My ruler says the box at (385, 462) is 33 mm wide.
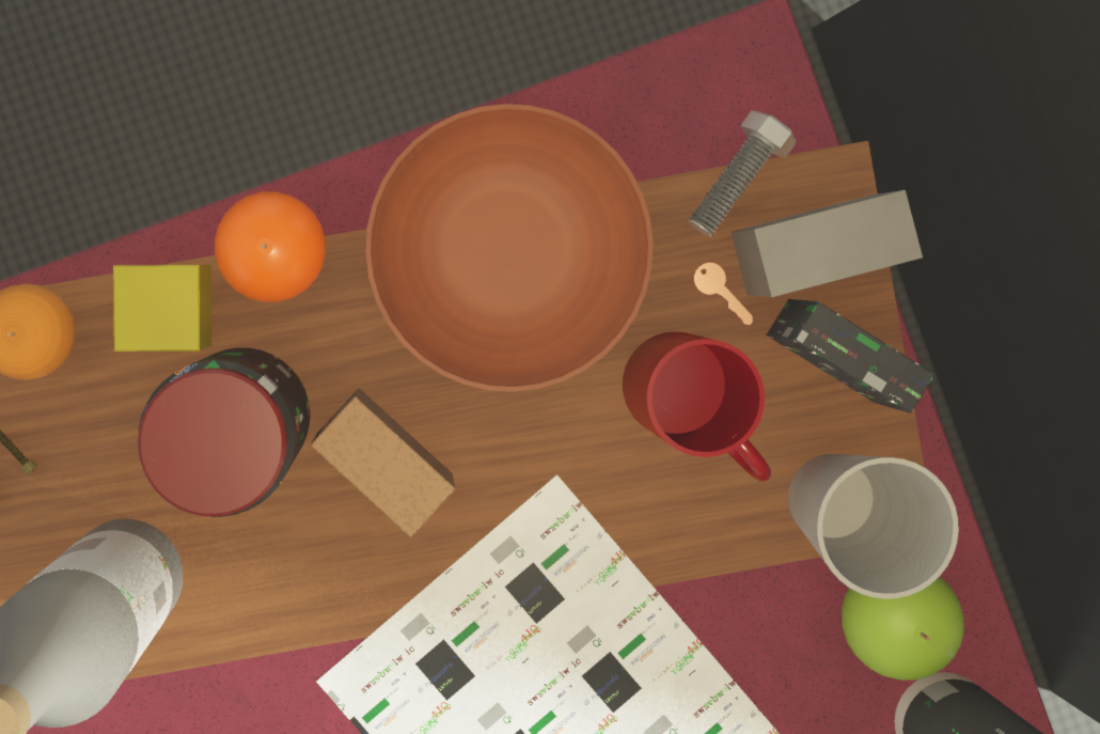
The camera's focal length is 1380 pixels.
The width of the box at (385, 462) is 33 mm.
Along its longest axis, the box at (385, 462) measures 61 mm.
